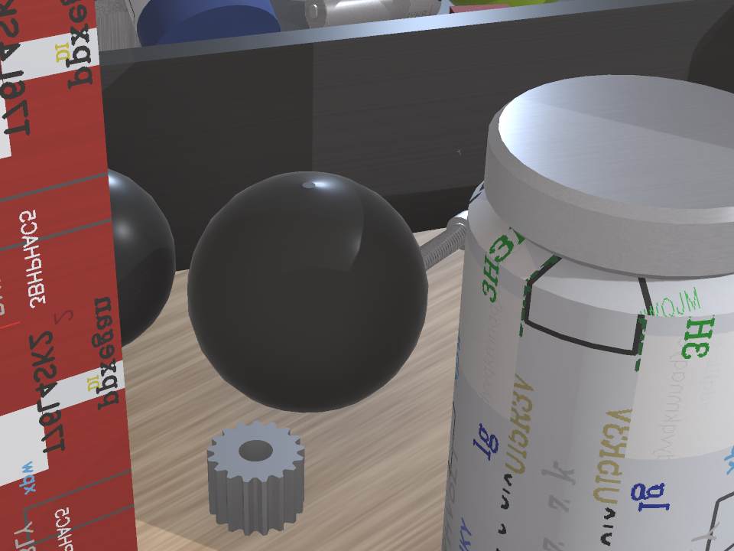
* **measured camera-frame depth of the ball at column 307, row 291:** 34 cm
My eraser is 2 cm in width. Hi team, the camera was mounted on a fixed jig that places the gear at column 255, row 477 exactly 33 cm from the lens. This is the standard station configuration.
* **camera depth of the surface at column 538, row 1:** 60 cm
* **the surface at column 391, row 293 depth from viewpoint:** 35 cm
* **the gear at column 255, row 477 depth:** 33 cm
